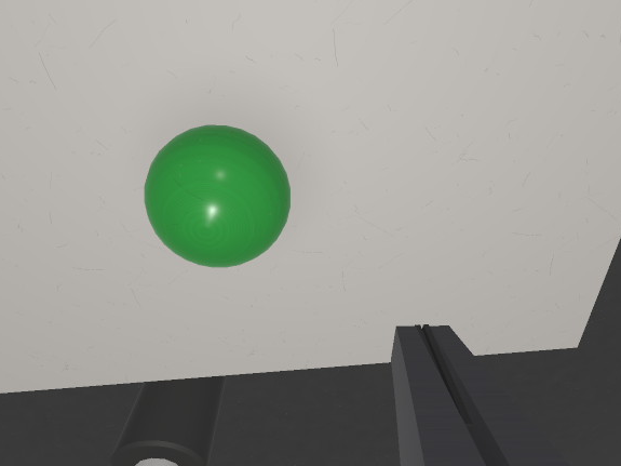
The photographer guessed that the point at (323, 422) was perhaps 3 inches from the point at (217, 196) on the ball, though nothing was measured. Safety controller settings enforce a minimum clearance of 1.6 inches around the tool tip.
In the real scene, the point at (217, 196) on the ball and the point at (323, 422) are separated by 63 inches, point to point.
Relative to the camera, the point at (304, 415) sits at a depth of 60 inches.
